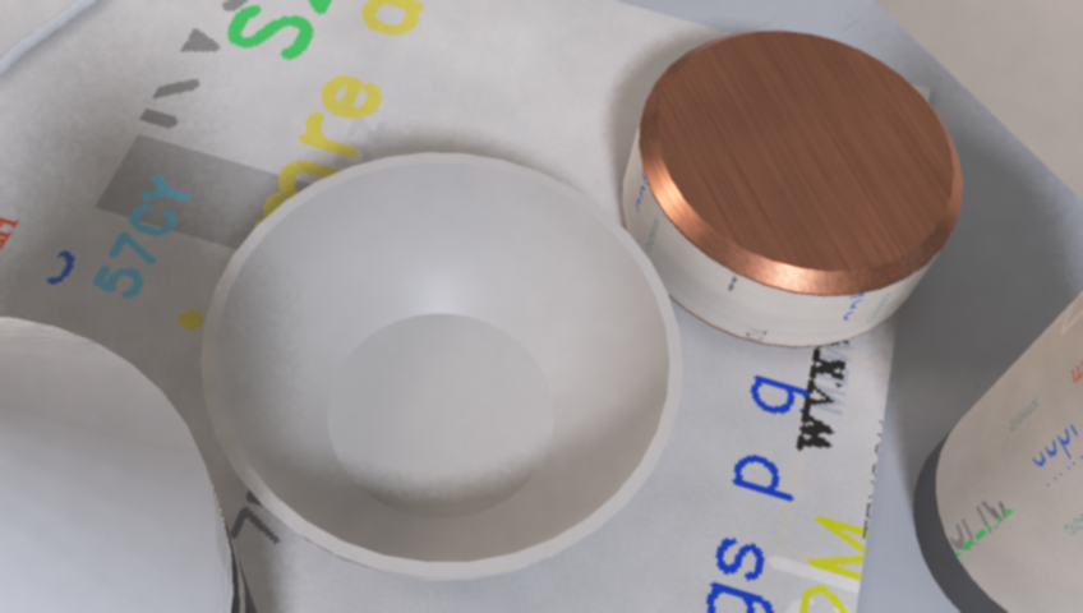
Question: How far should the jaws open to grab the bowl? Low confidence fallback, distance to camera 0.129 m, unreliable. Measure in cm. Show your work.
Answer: Distance from the camera: about 26.1 cm
Endpoints: (262, 221), (621, 508)
Apparent span = sqrt((621 - 262)^2 + (508 - 221)^2) = 460 px
Focal length: about 1200 px
True span = distance from the camera * apparent span / focal length = 26.1 * 460 / 1200 = 10.0 cm
